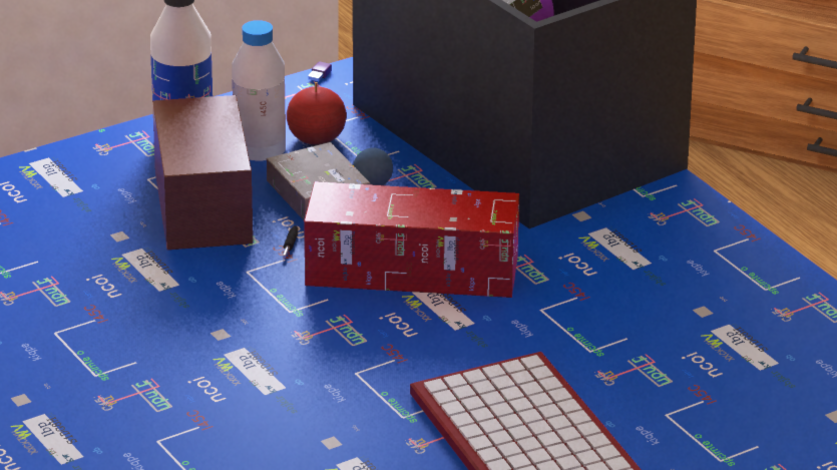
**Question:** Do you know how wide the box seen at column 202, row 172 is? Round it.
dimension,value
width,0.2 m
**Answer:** 0.2 m

